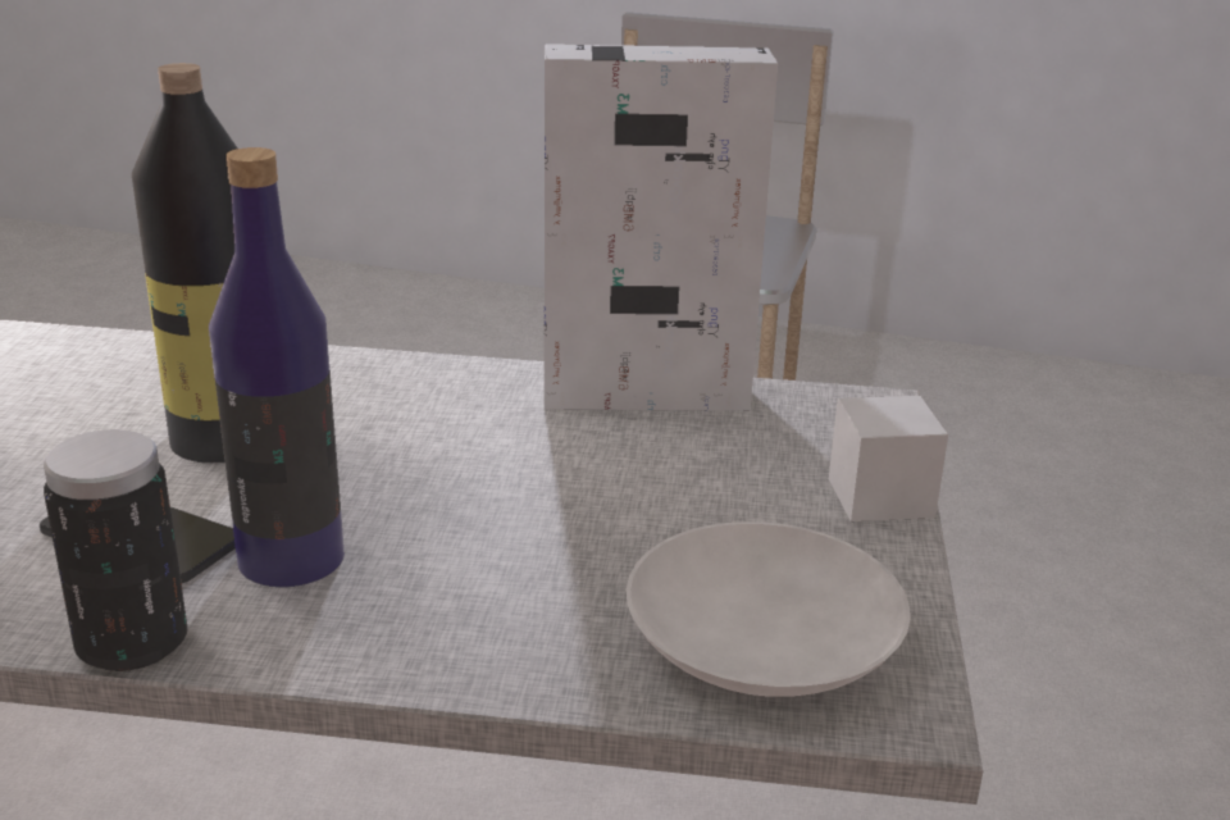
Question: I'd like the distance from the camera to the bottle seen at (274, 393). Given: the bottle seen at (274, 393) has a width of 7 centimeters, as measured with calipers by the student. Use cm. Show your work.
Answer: True span = 7.0 cm (from the question)
Edges: (215, 371), (328, 362)
Span in pixels = √((328 - 215)² + (371 - 362)²) = 113 px
Focal length ≈ 1360 px
Distance from the camera = focal length × true span / span in pixels = 1360 × 7.0 / 113 = 84.2 cm
